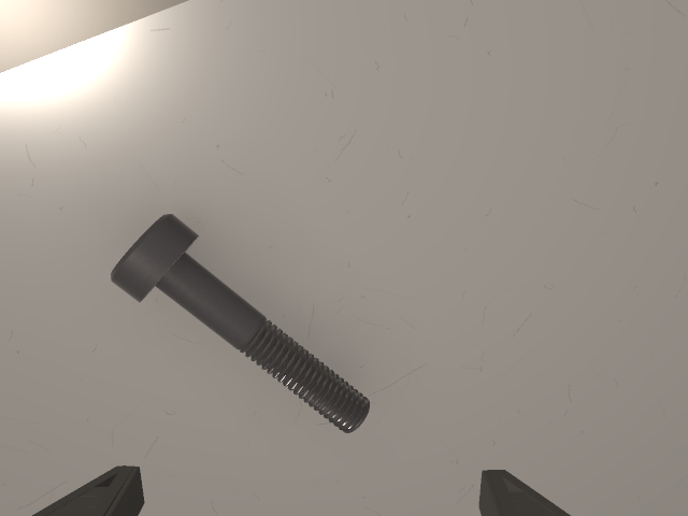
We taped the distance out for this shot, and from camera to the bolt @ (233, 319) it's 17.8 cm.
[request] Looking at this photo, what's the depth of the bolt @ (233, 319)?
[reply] 17.8 cm
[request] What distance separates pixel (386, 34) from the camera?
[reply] About 17.4 cm
